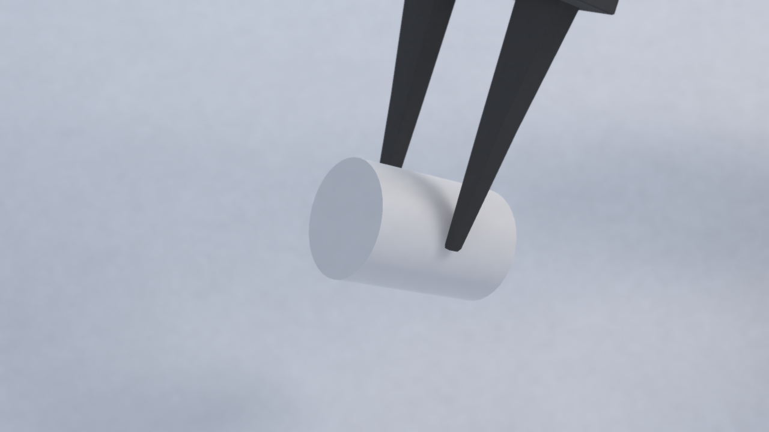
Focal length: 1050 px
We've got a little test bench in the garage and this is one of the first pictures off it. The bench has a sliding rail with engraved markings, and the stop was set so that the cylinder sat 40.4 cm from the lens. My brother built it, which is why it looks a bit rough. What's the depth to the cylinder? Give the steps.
Depth = 40.4 cm (your figure)
There's nothing to calculate: the depth is 40.4 cm.
